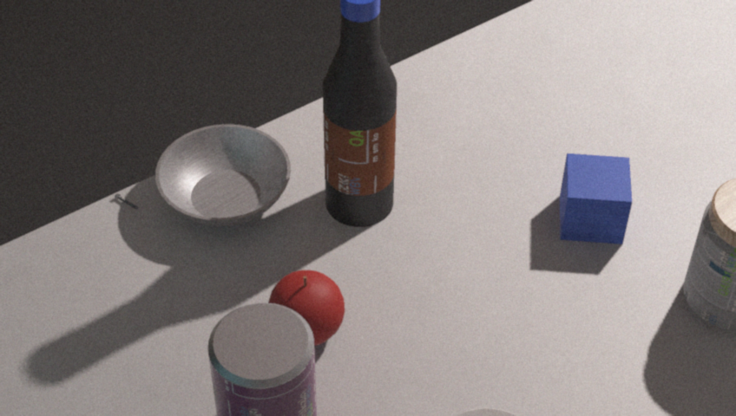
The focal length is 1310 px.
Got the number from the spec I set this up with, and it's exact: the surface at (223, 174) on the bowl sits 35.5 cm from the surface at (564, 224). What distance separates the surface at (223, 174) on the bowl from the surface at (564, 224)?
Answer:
35.5 cm.
